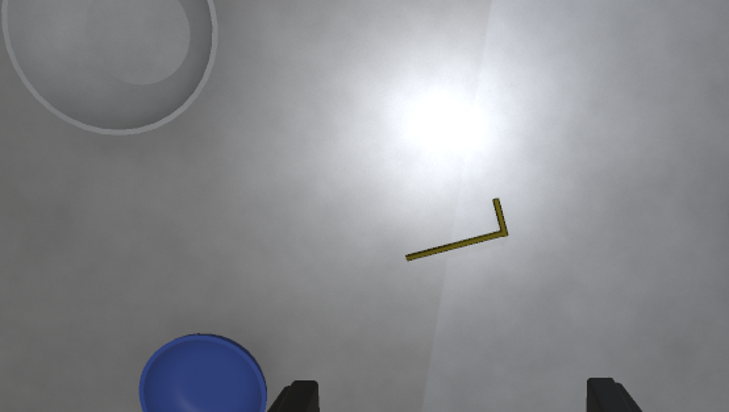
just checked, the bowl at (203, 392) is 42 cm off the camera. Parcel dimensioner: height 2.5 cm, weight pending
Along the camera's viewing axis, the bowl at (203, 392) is 42 cm out.
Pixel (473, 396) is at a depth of 40 cm.
